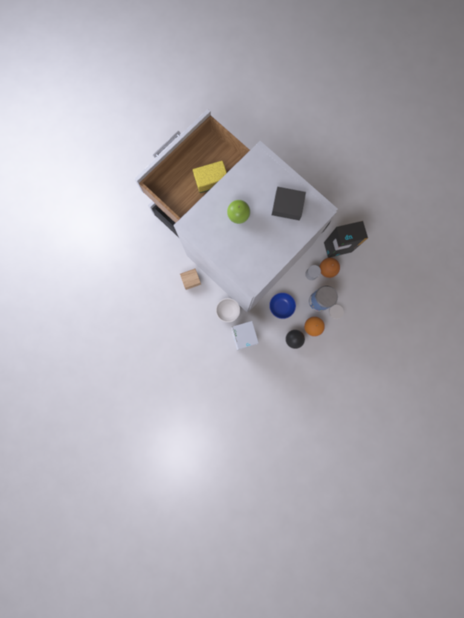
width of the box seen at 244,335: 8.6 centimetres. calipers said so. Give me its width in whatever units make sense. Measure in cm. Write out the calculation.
Physical size = 8.6 cm, as given
Answer: 8.6 cm
